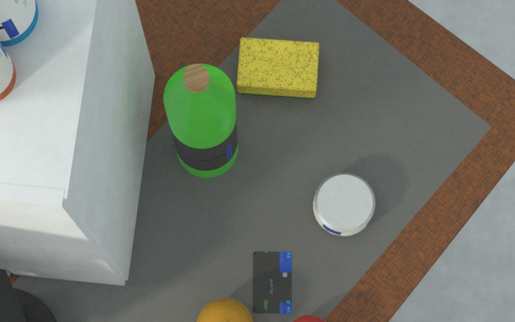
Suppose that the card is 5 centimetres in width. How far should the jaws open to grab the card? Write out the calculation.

Physical size ≈ 5.0 cm, as given
Answer: 5.0 cm
